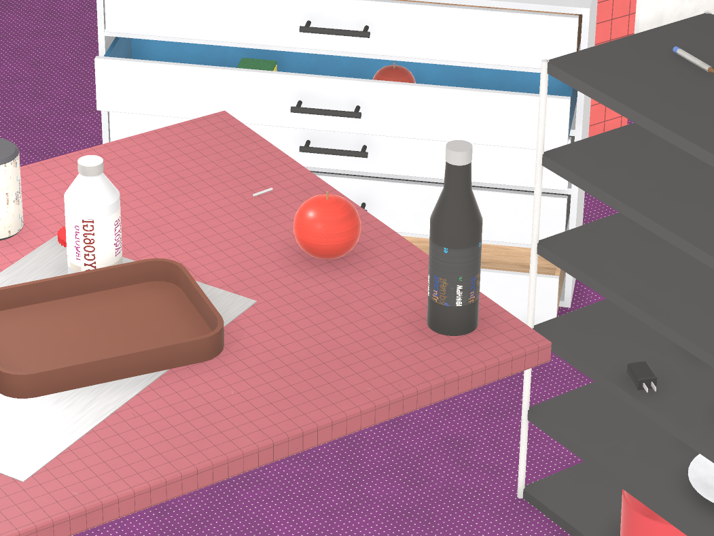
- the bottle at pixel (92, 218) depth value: 2.87 metres
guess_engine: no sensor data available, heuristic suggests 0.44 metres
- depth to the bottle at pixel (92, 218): 2.87 metres
